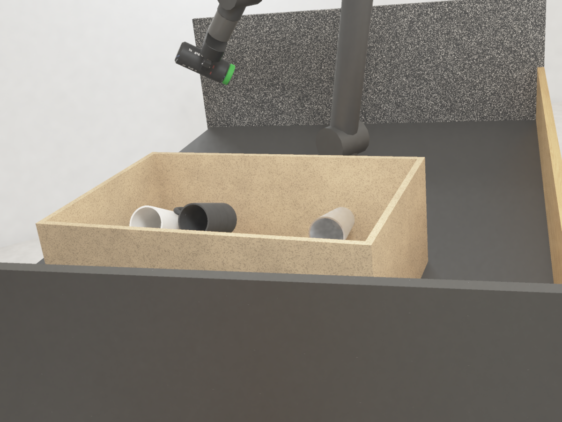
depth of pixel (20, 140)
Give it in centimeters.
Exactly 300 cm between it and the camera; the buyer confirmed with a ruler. 300
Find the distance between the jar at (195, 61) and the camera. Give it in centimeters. 159.7
